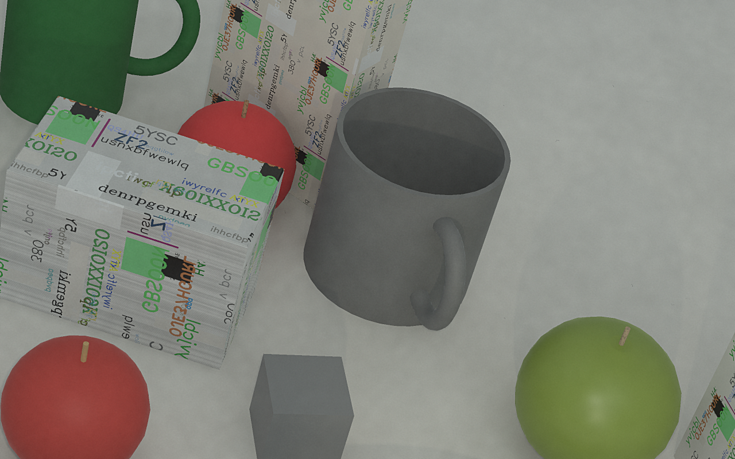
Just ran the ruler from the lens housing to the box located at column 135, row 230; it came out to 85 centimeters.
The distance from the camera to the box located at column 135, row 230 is 85 centimeters.
